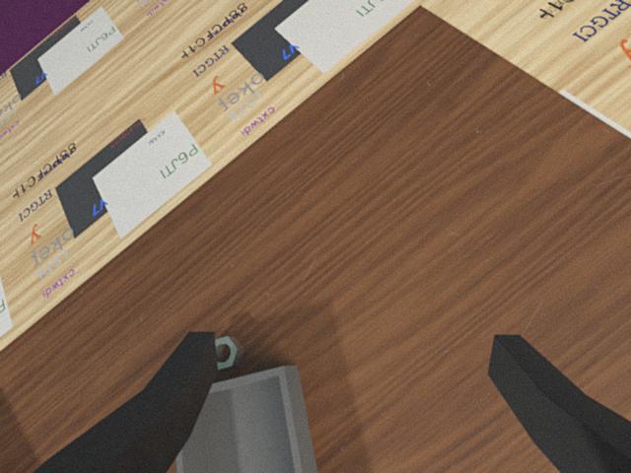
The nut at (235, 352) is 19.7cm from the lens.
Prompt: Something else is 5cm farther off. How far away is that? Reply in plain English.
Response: That comes to 24.7cm.

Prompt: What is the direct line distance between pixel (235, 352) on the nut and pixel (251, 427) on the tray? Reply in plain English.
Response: Straight line: 3.9cm.

